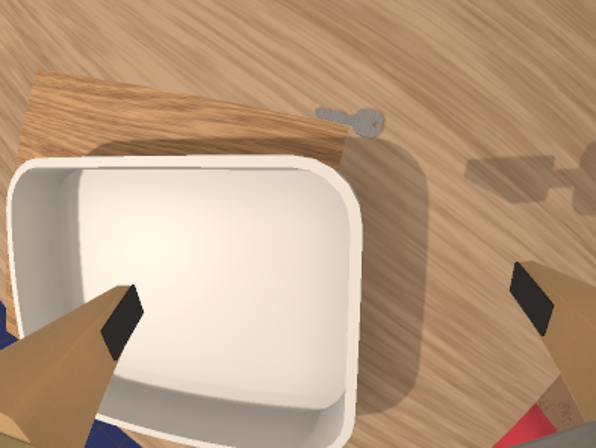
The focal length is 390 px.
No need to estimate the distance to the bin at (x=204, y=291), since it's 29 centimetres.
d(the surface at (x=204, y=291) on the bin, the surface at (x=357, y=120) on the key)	17 centimetres
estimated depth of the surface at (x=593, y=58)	23 centimetres
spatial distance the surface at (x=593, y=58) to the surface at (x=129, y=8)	40 centimetres
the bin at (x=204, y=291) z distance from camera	29 centimetres
